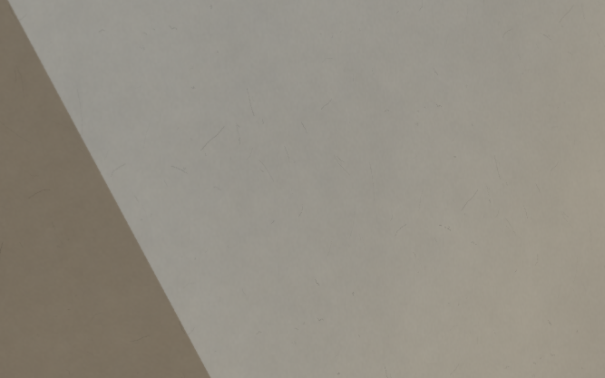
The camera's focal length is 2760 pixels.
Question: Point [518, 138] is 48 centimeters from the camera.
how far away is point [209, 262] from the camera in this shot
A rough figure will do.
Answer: about 39 centimeters

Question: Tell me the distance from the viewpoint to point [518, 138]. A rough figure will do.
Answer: 48 centimeters

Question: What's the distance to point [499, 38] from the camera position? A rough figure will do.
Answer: about 48 centimeters

